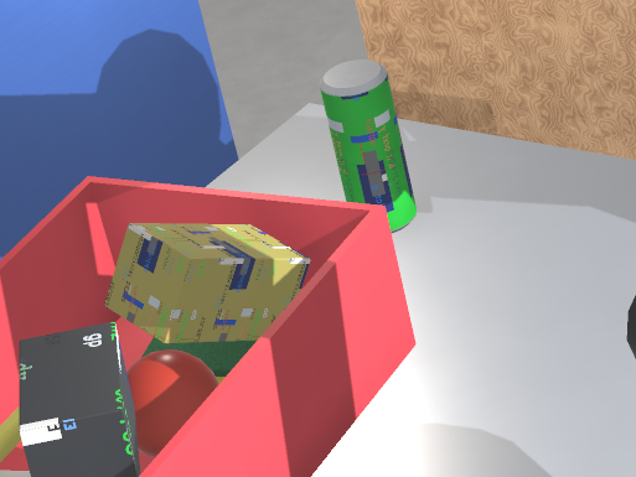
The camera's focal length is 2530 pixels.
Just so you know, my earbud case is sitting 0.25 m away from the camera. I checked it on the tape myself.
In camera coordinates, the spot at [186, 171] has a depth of 2.28 m.
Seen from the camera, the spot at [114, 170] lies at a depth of 2.21 m.
